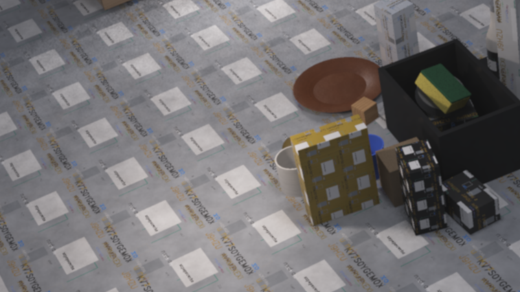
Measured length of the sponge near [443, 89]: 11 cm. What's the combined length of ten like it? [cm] 110
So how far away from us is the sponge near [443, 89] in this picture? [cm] 268
